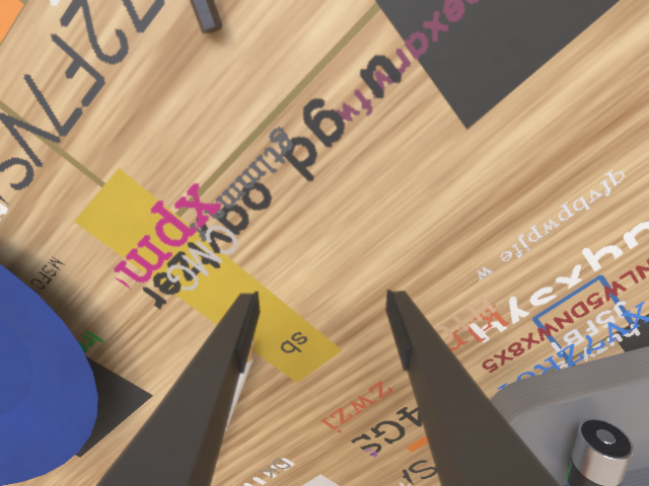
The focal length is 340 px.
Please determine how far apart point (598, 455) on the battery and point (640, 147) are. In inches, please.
Around 6.8 inches.
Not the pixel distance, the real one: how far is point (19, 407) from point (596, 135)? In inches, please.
About 12.5 inches, straight-line.
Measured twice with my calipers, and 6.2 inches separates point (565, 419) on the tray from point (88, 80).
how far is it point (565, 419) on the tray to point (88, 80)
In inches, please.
According to the information above, 6.2 inches.
